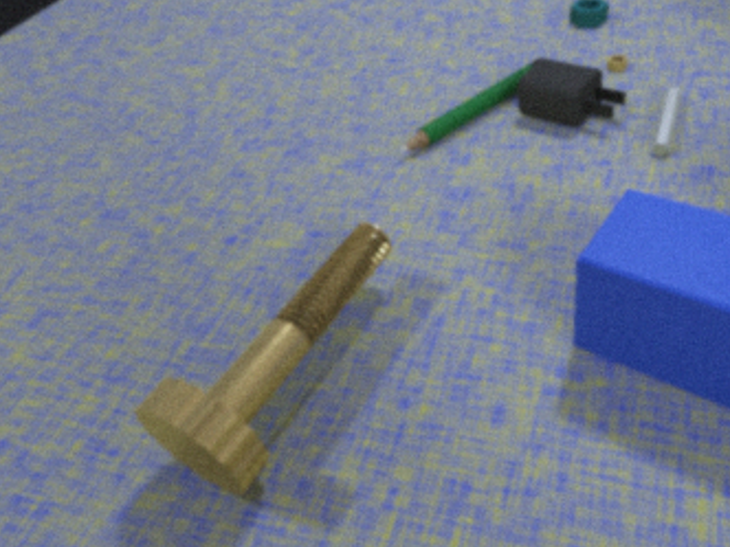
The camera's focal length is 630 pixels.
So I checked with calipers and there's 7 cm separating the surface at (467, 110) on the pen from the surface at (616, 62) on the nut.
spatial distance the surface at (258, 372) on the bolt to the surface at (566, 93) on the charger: 15 cm
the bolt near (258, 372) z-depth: 15 cm
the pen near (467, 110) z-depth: 25 cm
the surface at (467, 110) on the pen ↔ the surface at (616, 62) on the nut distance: 7 cm
